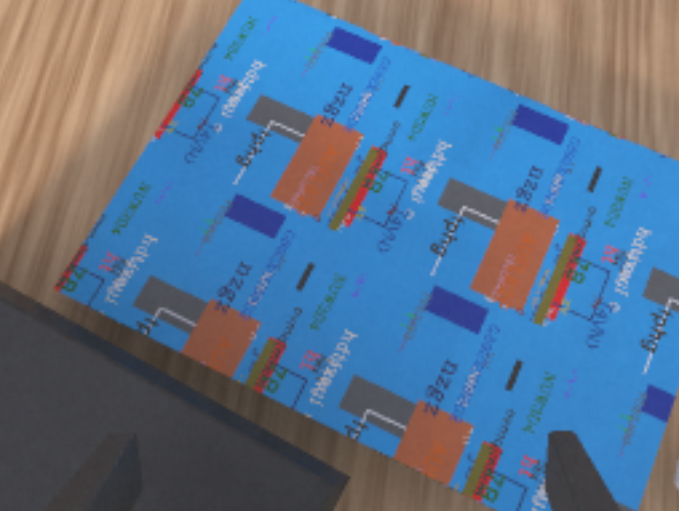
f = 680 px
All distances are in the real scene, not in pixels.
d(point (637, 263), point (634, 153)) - 4 cm
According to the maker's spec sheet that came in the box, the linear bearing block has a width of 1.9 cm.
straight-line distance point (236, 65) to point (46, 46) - 9 cm
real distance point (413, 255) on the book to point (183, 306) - 7 cm
